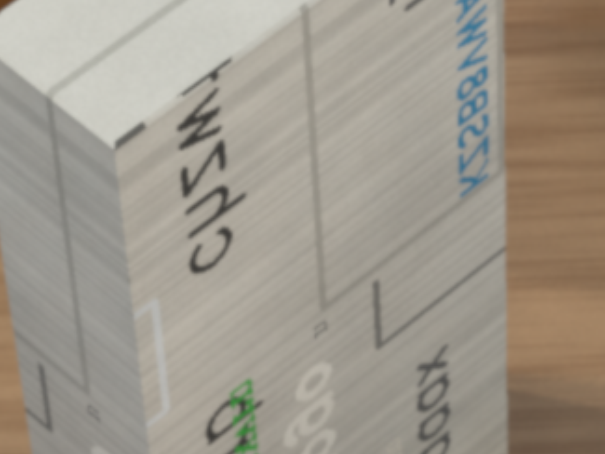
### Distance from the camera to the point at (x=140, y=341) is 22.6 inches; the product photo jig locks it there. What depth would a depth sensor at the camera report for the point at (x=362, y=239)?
23.7 inches

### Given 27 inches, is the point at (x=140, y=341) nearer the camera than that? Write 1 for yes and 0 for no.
1

